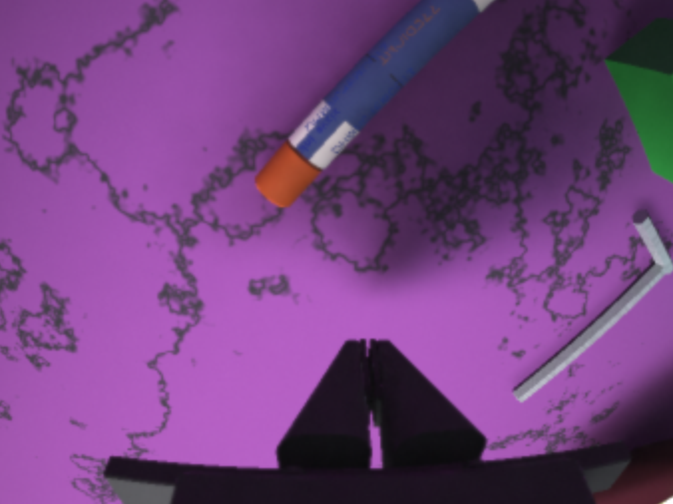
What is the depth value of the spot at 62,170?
4.2 in
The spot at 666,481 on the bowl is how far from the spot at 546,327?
4.1 in
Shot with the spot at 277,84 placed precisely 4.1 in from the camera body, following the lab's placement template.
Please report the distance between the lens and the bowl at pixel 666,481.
5.5 in
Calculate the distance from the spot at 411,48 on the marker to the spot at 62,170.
3.9 in
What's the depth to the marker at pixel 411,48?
3.6 in
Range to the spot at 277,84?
4.1 in
